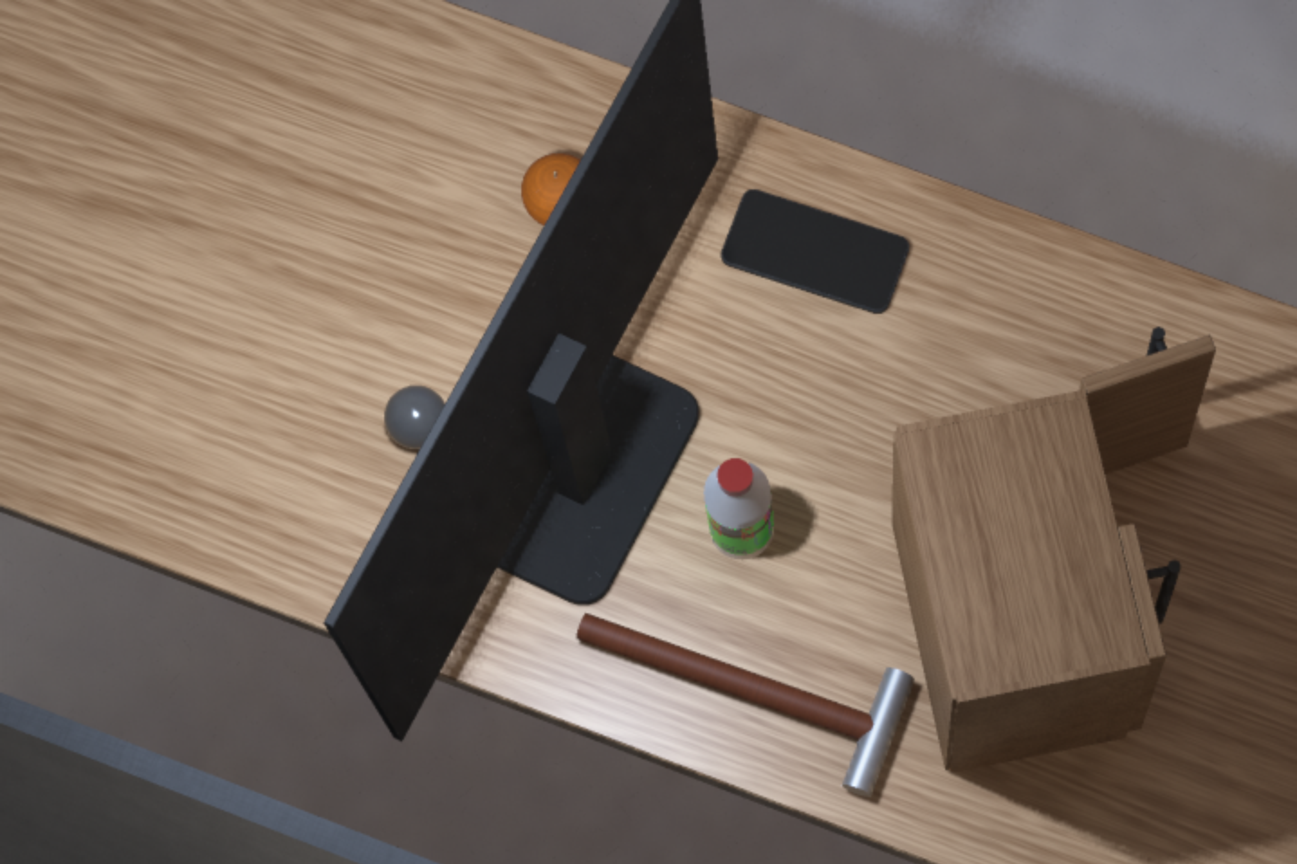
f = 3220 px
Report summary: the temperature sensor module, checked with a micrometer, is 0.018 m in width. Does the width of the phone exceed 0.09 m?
No.

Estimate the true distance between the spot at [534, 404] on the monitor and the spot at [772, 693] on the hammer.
0.35 m.

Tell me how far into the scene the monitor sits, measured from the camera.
2.61 m.

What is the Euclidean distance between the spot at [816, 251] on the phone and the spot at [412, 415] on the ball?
0.39 m.

